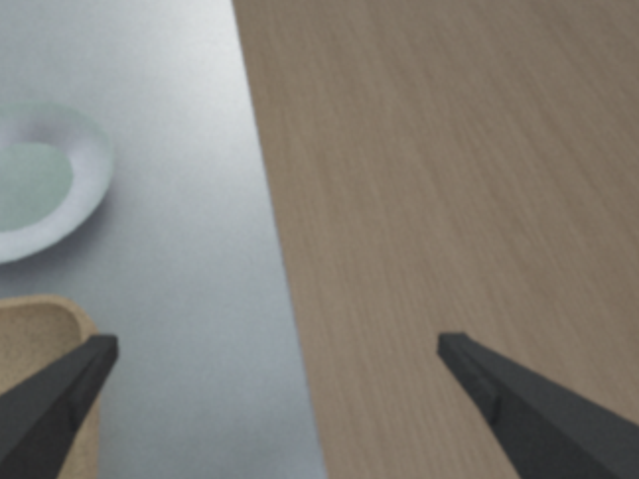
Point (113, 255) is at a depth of 30 cm.
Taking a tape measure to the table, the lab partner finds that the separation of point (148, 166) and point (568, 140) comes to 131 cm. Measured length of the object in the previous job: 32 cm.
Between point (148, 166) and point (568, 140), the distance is 131 cm.
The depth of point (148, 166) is 34 cm.
